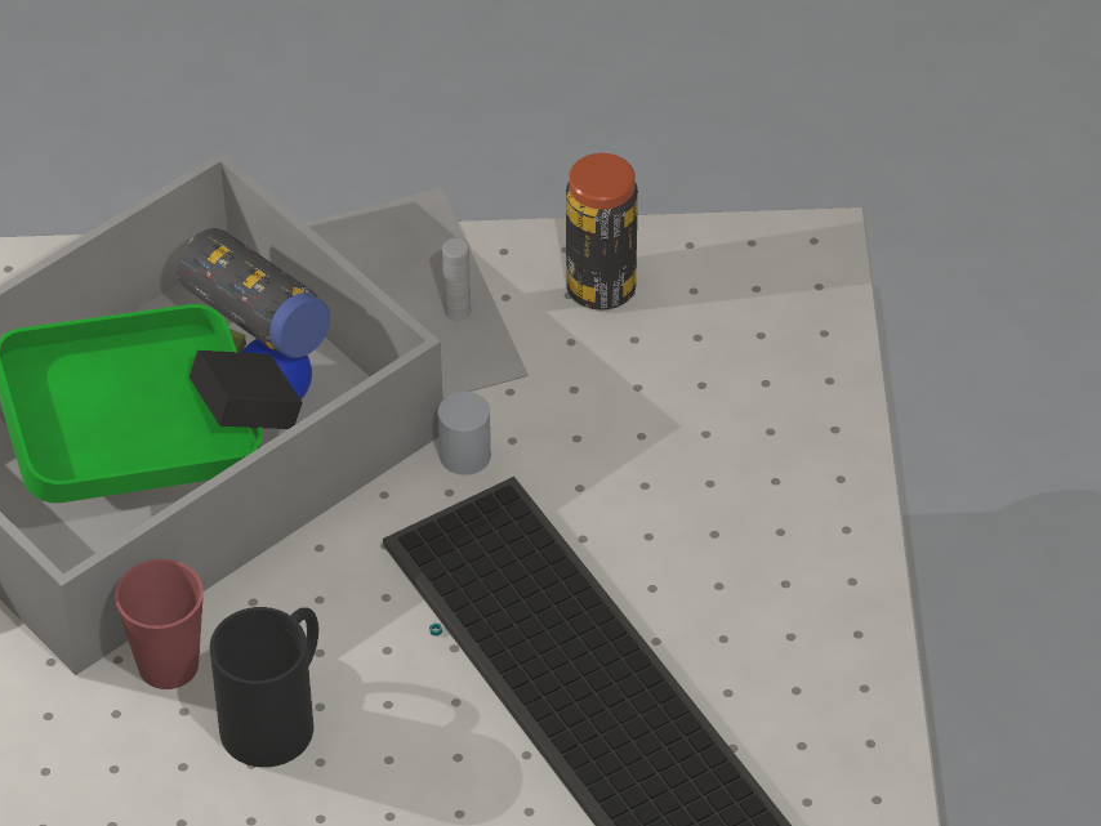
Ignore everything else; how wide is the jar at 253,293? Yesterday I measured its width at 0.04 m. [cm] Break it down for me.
True size ≈ 4.0 cm, as given
So the width is 4.0 cm.
